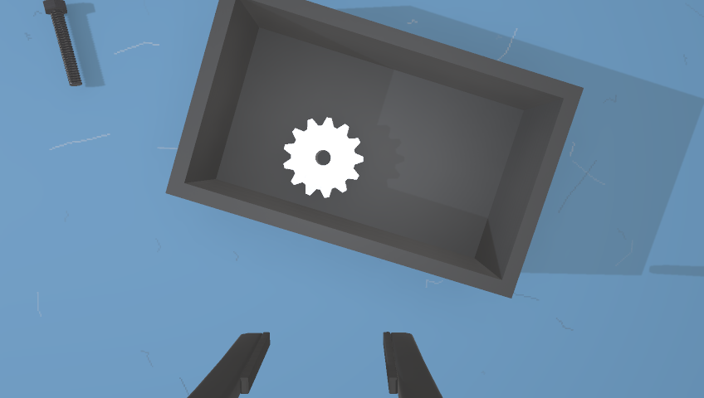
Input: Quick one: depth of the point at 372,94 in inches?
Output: about 9 in
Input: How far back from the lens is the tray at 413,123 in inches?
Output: about 9 in
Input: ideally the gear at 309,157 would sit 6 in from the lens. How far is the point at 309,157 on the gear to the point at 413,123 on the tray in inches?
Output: about 2 in
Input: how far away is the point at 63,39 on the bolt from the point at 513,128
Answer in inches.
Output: about 9 in
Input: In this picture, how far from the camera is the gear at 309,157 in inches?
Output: about 9 in
